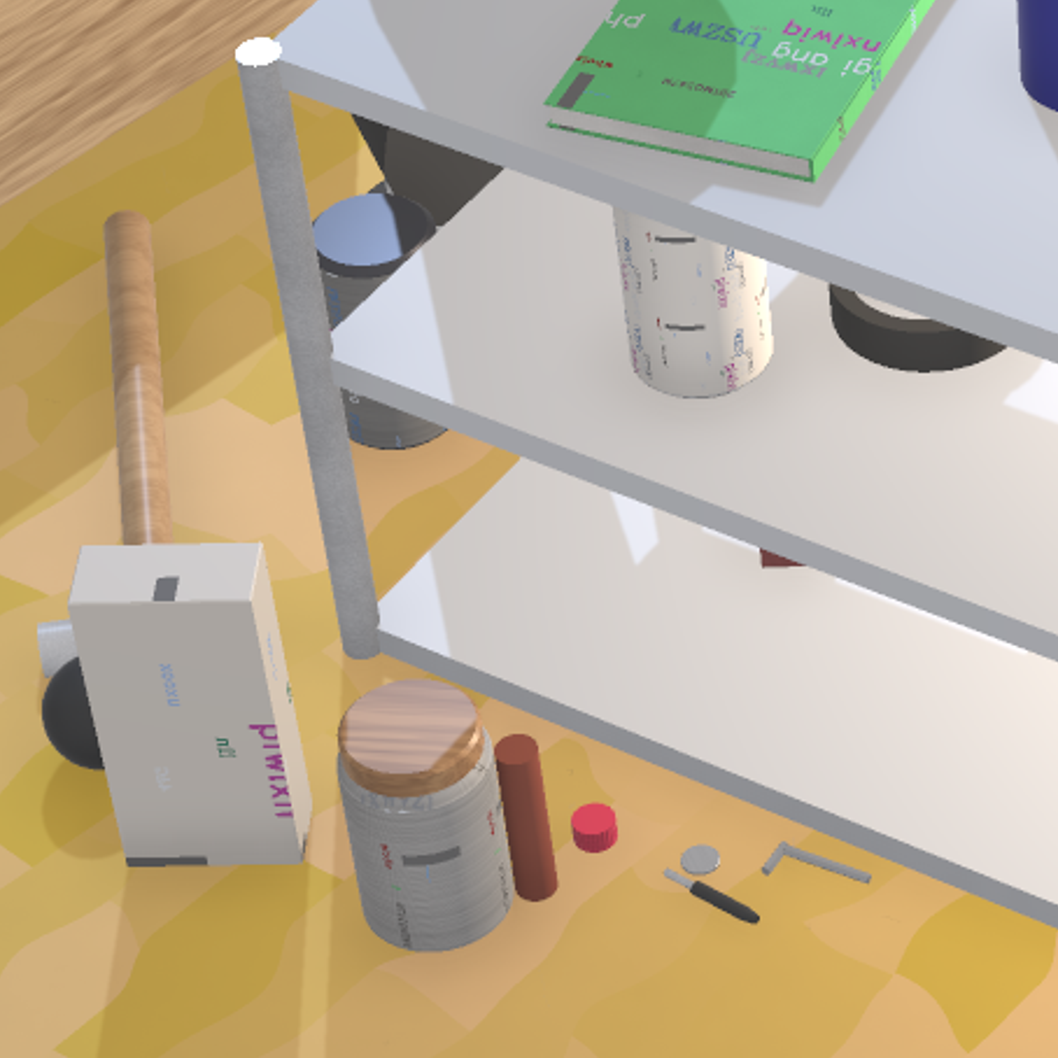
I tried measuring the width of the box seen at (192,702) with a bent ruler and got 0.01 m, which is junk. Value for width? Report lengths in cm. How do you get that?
Distance from the camera ~ 227.4 cm
Endpoints: (95, 723), (289, 686)
Size in the image = sqrt((289 - 95)**2 + (723 - 686)**2) = 197 px
Focal length ~ 4970 px
Actual size = distance from the camera * size in the image / focal length = 227.4 * 197 / 4970 = 9.0 cm
